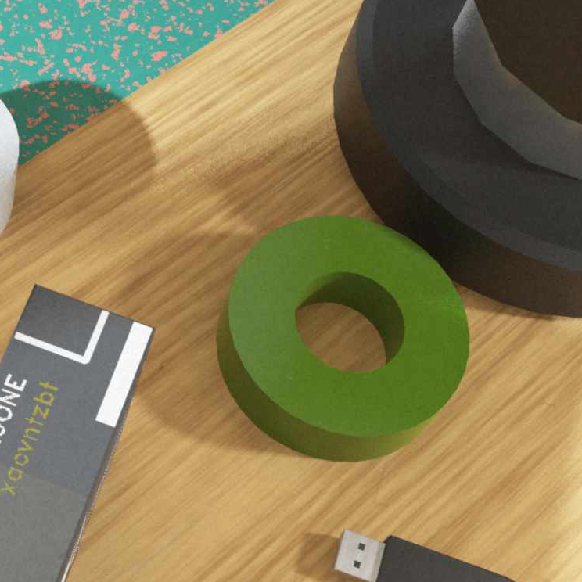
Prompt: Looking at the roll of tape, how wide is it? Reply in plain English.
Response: 7 centimetres

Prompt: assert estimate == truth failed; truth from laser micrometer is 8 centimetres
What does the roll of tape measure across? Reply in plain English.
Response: It's 8 centimetres.

